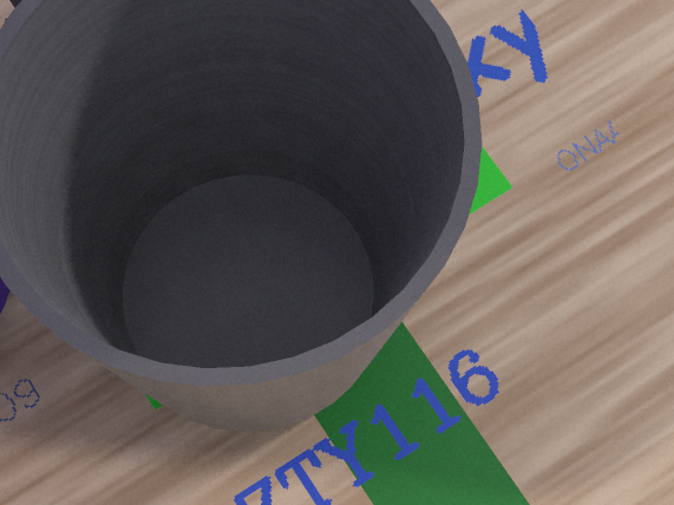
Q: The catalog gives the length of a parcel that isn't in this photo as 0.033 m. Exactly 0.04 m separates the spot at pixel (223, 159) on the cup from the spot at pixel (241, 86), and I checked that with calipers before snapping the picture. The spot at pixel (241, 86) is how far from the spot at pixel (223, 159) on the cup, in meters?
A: 0.04 m.
